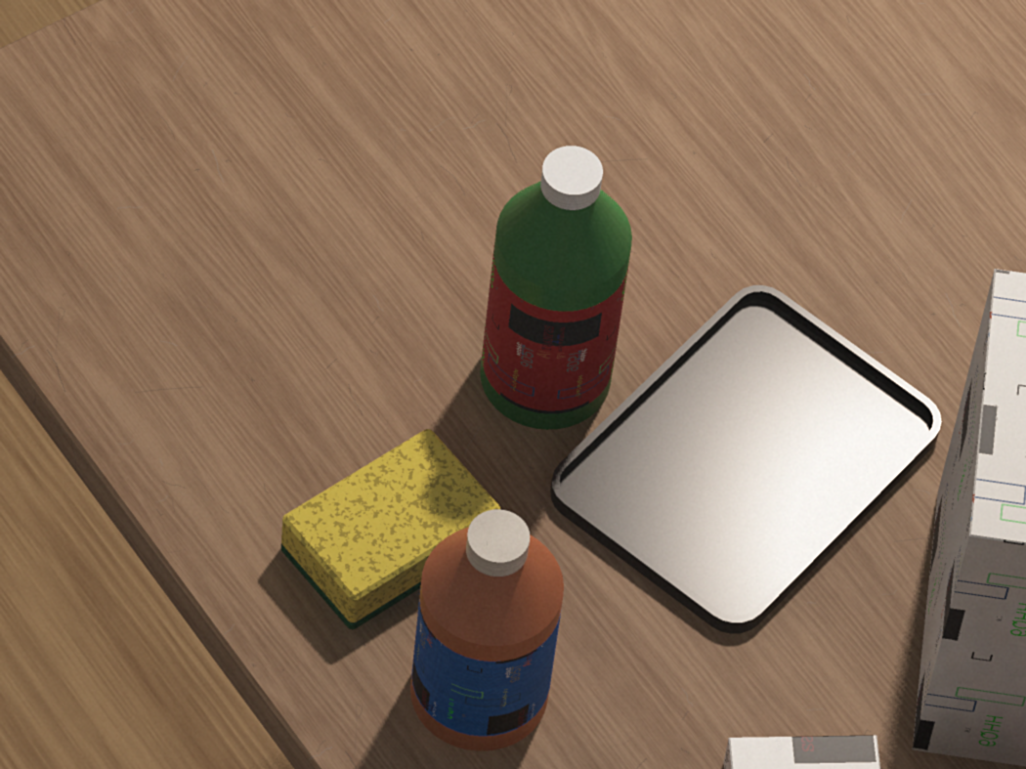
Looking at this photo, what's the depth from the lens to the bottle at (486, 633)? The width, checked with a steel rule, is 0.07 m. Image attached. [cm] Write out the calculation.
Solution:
Real span = 7.0 cm (from the question)
Edge pixels: (417, 621), (556, 638)
Apparent span = √((556 - 417)² + (638 - 621)²) = 140 px
Focal length ≈ 5130 px
Depth = focal length · real span / apparent span = 5130 · 7.0 / 140 = 256.5 cm
